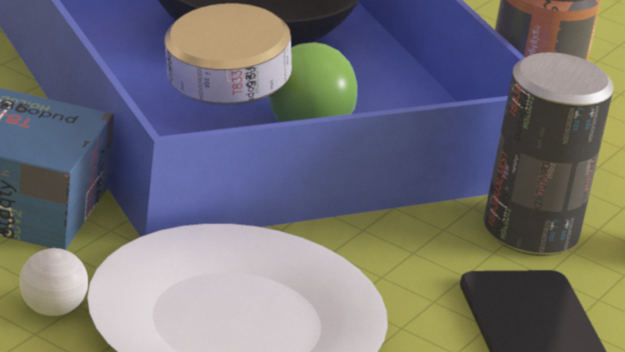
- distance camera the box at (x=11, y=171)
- 1194 millimetres or so.
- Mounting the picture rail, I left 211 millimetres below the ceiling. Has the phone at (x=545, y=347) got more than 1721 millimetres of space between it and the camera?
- no
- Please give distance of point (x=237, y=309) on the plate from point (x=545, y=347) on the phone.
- ~189 millimetres
